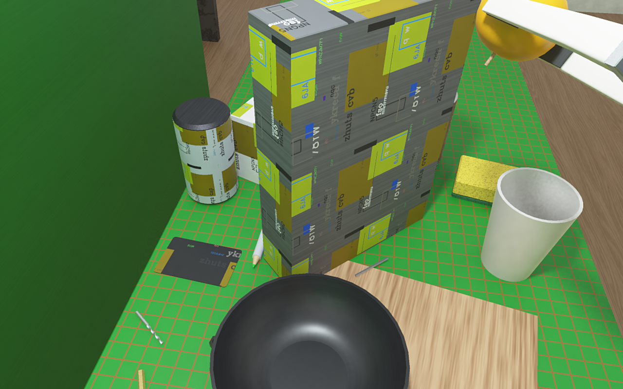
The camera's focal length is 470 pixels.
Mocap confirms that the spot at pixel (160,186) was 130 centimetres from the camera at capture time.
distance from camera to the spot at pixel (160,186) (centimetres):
130
